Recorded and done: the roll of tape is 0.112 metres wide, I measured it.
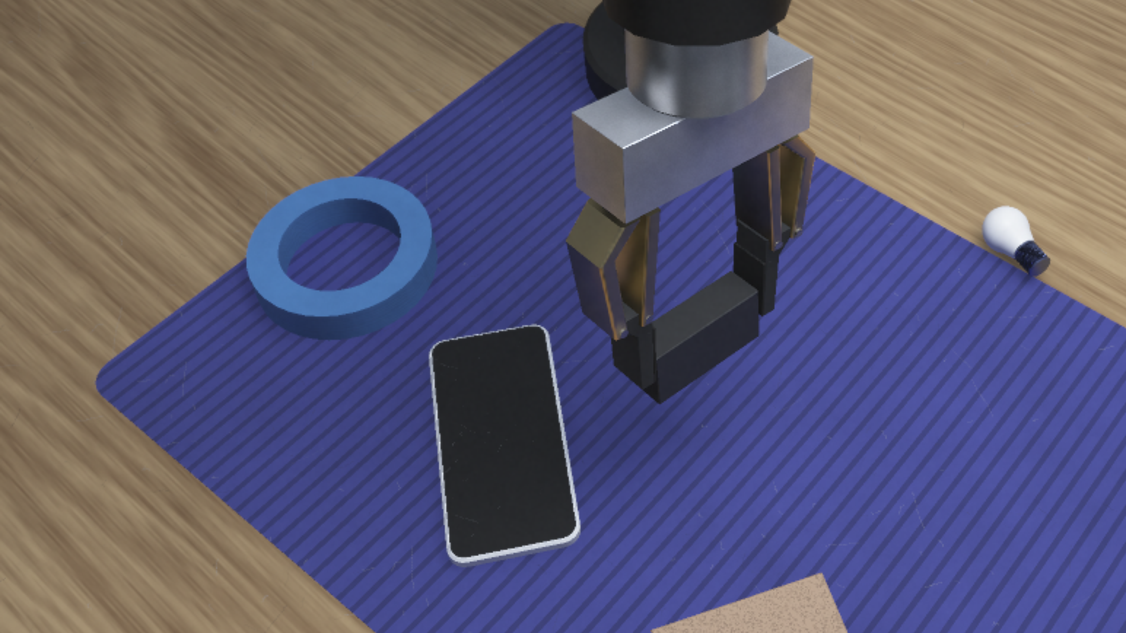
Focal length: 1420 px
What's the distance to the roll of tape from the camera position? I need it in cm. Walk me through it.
Actual size = 11.2 cm, as given
Opposite edges: (254, 287), (431, 228)
Size in pixels = sqrt((431 - 254)^2 + (287 - 228)^2) = 187 px
Depth = focal length * actual size / size in pixels = 1420 * 11.2 / 187 = 85.0 cm
